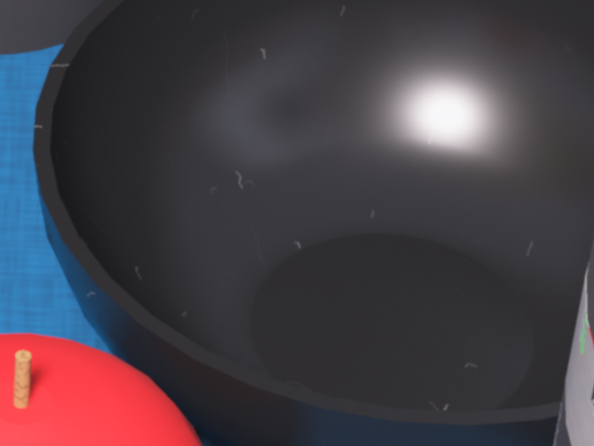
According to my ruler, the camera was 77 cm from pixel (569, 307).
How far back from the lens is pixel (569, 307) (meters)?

That's given as 0.77 metres.

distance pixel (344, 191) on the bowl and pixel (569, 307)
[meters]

It comes to 0.061 metres.

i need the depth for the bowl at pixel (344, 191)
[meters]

It's 0.792 metres away.

